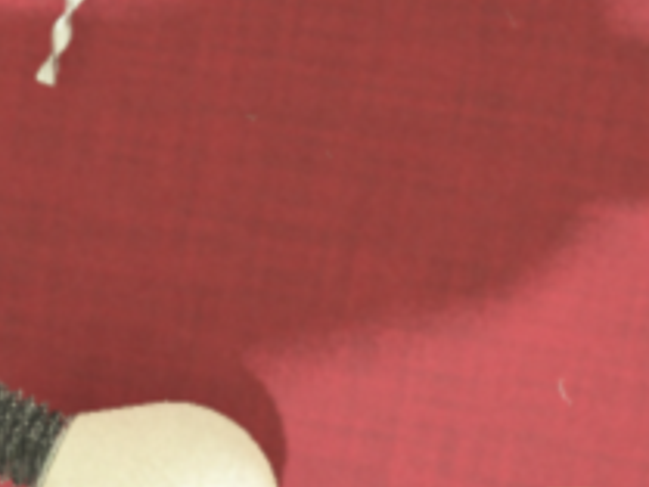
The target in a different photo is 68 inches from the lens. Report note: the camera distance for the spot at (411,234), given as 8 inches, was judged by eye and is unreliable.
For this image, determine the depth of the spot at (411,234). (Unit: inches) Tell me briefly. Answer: 9.4 inches, roughly.
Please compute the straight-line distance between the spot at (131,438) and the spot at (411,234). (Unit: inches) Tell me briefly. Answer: approx 2.5 inches
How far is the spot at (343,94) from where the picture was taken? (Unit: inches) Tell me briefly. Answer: Estimated at 9.3 inches.
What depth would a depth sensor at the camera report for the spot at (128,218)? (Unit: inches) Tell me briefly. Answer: 9.4 inches, roughly.
